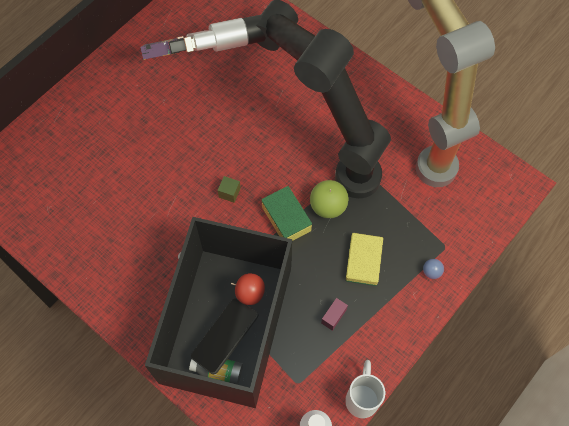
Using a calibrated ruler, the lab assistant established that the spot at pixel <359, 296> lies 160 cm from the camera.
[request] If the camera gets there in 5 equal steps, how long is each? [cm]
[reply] 32 cm
